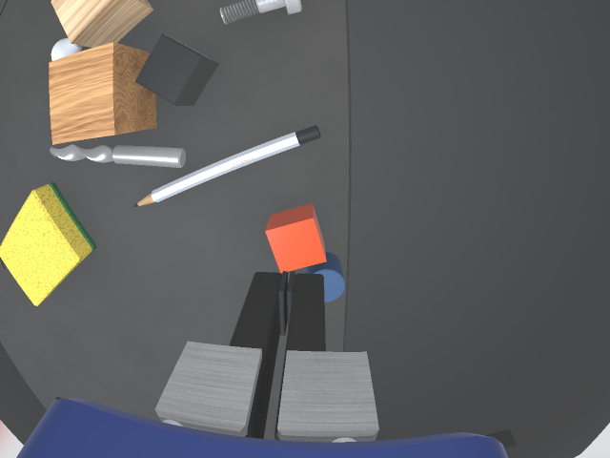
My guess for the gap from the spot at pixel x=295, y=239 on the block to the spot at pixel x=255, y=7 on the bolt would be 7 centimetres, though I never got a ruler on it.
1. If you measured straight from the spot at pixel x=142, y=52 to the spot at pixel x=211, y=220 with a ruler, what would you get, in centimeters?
approximately 12.3 cm
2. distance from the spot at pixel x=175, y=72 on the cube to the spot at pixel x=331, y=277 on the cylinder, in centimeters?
approximately 15.4 cm
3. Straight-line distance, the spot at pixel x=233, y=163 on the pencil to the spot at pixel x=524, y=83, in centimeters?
approximately 125.4 cm
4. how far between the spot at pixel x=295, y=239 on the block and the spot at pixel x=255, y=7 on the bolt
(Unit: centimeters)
approximately 14.1 cm
